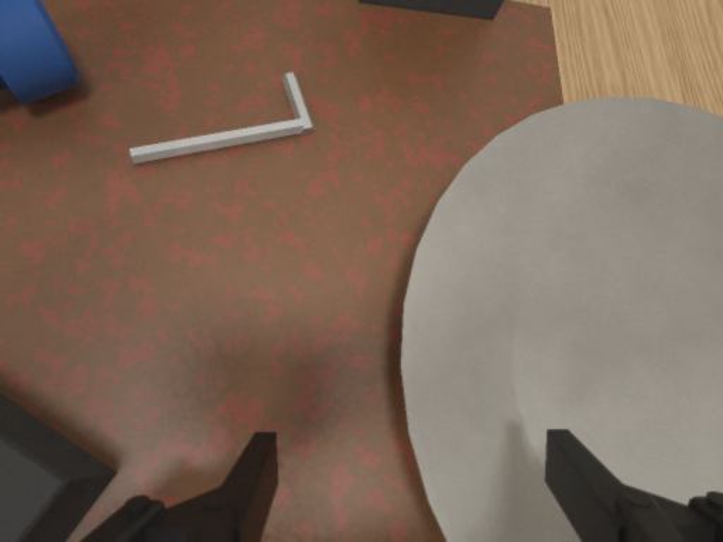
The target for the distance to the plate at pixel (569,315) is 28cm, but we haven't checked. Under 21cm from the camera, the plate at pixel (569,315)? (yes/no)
Yes.
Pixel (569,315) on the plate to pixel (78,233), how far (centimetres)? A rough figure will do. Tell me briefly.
About 16cm, straight-line.
